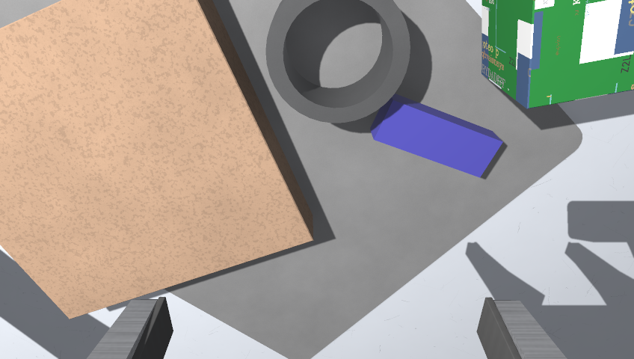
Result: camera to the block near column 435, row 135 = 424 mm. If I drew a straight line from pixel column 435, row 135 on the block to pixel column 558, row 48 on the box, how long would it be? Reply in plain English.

The 3D distance between pixel column 435, row 135 on the block and pixel column 558, row 48 on the box comes to 135 mm.

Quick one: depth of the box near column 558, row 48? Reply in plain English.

The distance from the camera to the box near column 558, row 48 is 314 mm.

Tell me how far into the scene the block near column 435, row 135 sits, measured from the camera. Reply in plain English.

The distance from the camera to the block near column 435, row 135 is 424 mm.

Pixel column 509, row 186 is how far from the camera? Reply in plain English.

The z-distance from the camera to pixel column 509, row 186 is 487 mm.

